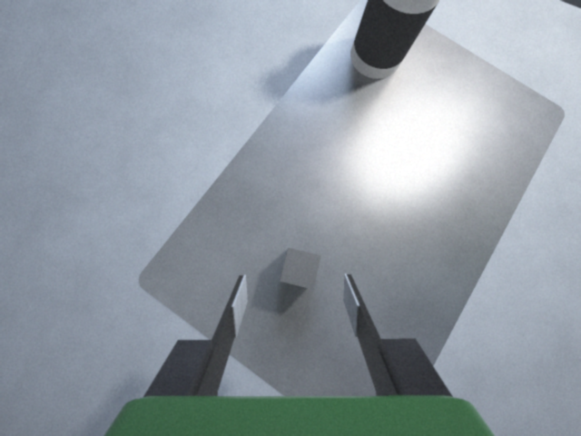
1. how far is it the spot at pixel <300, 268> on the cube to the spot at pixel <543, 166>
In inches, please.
Close to 11.9 inches.
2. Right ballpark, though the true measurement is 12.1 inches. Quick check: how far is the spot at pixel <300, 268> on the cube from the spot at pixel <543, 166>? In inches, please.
It comes to 12.1 inches.
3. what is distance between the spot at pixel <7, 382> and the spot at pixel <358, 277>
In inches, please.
Straight line: 13.3 inches.
